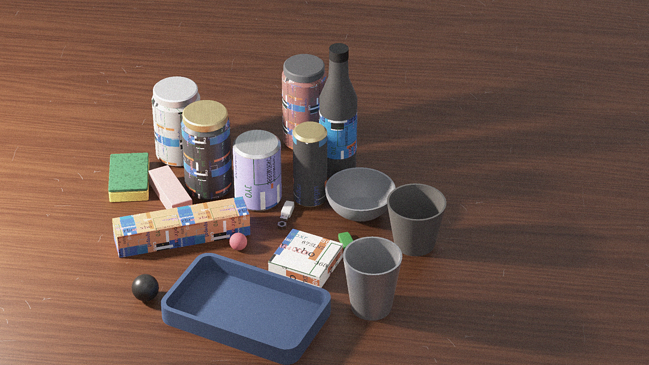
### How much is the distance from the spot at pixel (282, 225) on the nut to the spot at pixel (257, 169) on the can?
0.1 m

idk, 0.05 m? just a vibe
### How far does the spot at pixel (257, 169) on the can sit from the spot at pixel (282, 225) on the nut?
0.1 m

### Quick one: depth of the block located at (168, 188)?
2.45 m

